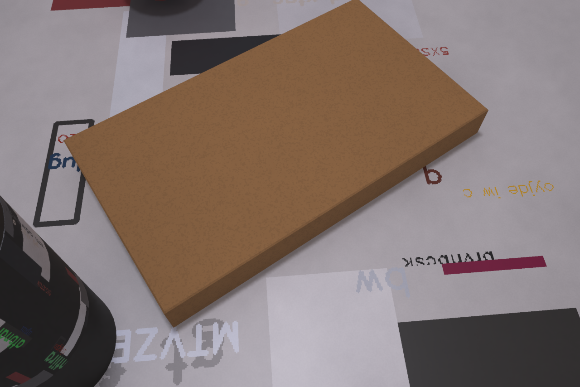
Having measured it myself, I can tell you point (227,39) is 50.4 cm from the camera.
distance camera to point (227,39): 50.4 cm
